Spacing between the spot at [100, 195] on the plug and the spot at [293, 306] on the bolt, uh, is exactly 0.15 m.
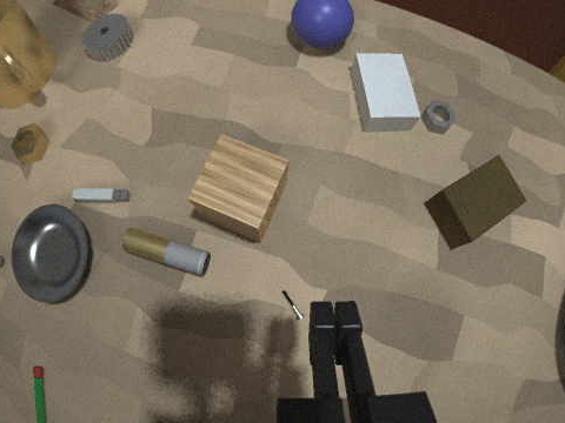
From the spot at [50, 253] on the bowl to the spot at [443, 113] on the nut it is 0.31 m.
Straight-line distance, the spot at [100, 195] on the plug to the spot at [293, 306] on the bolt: 0.15 m.
